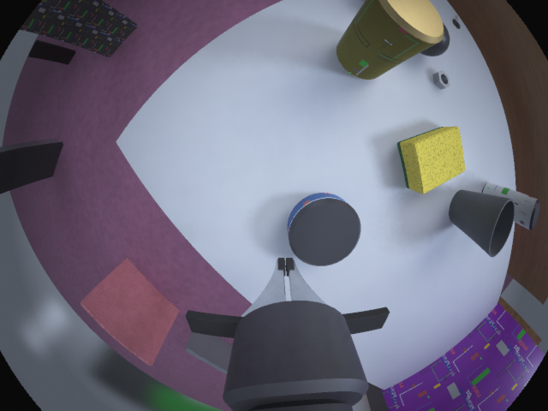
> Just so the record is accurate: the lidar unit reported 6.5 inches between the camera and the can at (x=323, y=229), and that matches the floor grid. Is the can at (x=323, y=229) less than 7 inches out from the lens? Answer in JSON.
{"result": true}
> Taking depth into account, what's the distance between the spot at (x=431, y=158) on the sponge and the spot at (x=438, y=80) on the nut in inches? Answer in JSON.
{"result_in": 4.2}
